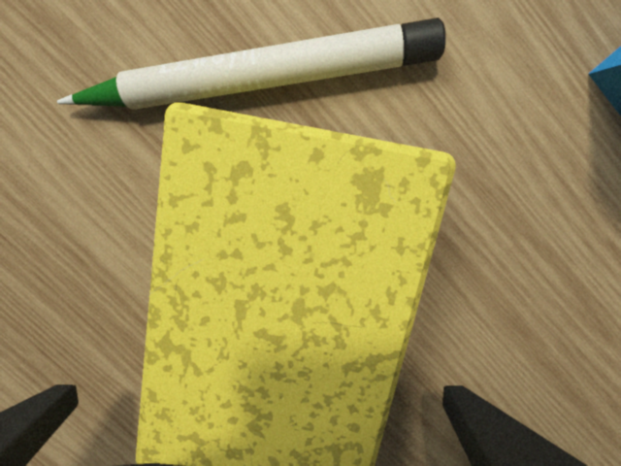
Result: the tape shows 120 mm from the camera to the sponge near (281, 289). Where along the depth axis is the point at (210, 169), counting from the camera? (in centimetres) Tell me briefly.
The depth at the point at (210, 169) is 11.3 cm.

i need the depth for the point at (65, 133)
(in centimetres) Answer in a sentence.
The distance from the camera to the point at (65, 133) is 15.6 cm.

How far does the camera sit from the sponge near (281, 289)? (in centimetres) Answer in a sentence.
Along the camera's viewing axis, the sponge near (281, 289) is 12 cm out.

